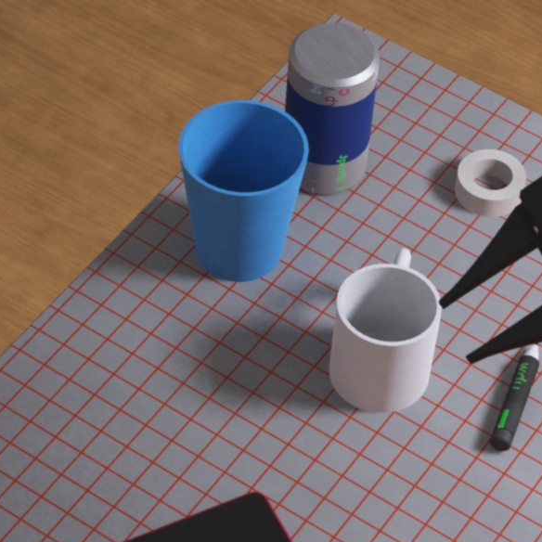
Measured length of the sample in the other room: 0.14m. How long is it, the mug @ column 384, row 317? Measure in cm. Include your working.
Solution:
Distance ≈ 137.1 cm
Edges: (373, 412), (396, 254)
Size in the image = √((396 - 373)² + (412 - 254)²) = 160 px
Focal length ≈ 1950 px
Actual size = distance · size in the image / focal length = 137.1 · 160 / 1950 = 11.2 cm
